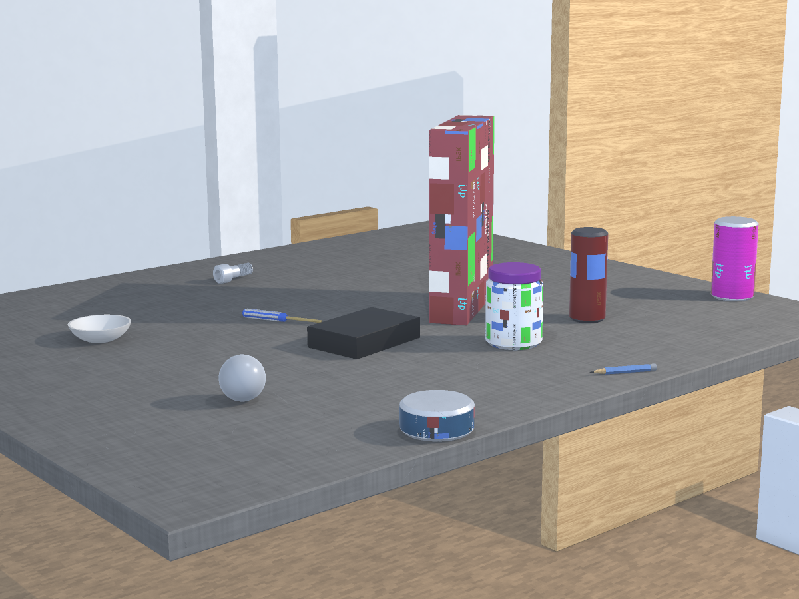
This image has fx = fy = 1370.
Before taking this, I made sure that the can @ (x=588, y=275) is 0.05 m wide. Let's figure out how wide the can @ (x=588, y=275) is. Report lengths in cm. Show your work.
Real span = 5.0 cm (your figure)
So the width is 5.0 cm.
